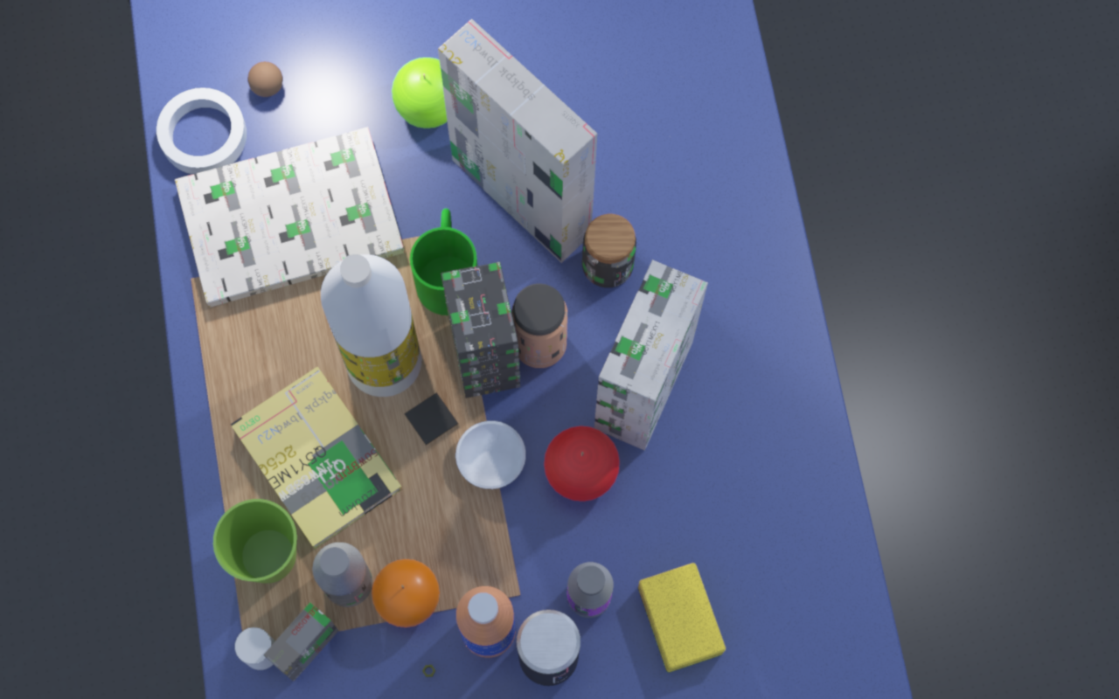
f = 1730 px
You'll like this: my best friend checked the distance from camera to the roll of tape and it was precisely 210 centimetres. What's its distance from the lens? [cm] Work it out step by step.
Distance from the camera ≈ 210.0 cm (as stated)
No estimate is needed, so the answer is 210.0 cm.
